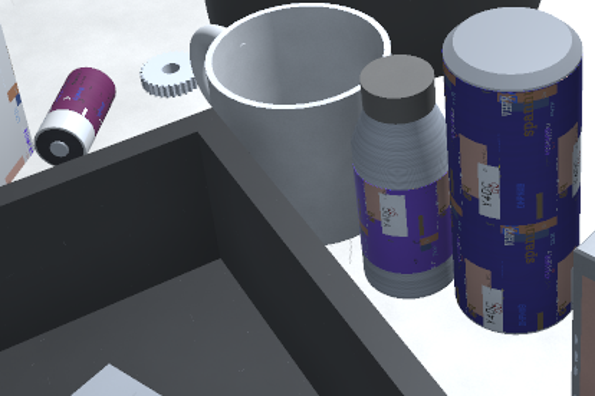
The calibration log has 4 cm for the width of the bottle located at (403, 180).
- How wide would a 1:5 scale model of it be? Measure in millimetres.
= 8
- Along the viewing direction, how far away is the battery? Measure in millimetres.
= 716
